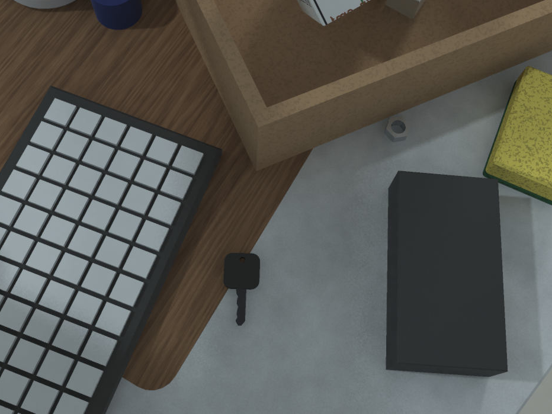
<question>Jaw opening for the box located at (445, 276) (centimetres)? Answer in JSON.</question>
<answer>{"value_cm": 7.2}</answer>
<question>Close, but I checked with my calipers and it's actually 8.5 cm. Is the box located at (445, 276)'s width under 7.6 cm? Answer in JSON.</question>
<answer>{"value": false}</answer>
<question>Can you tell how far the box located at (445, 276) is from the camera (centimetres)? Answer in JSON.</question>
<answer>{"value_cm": 52.5}</answer>
